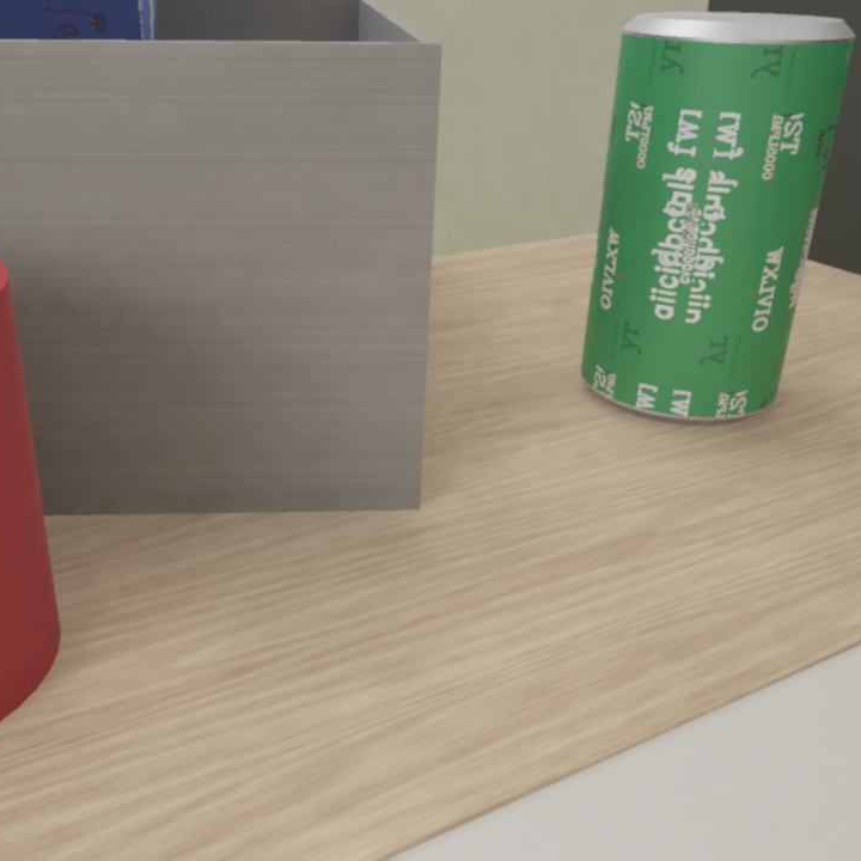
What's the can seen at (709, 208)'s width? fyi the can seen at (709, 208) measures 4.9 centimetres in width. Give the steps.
Actual size = 4.9 cm (given)
There's nothing to calculate: the width is 4.9 cm.
